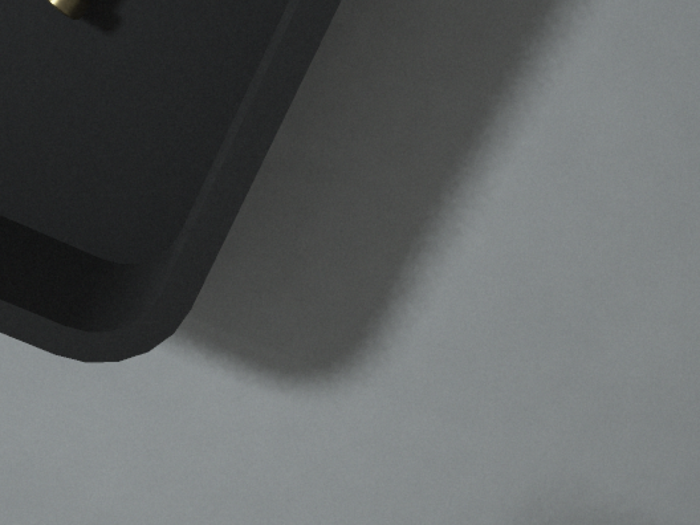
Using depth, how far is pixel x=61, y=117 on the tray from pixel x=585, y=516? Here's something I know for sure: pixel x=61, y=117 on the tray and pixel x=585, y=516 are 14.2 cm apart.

14.2 cm

